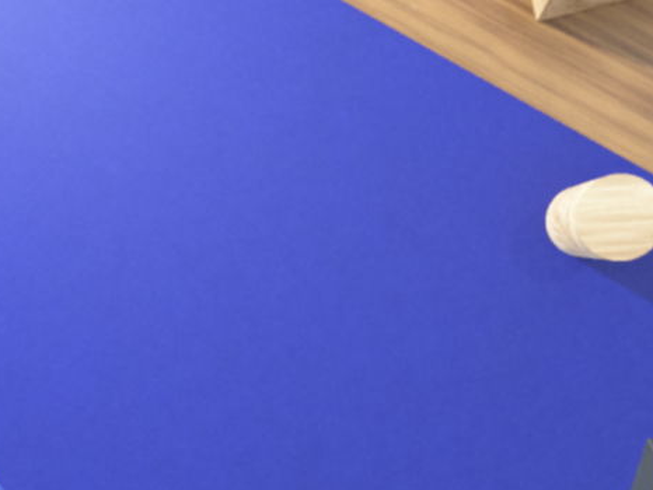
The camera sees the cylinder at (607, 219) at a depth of 0.271 m.
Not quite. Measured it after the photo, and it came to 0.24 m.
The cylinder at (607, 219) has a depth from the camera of 0.24 m.
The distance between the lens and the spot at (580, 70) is 0.293 m.
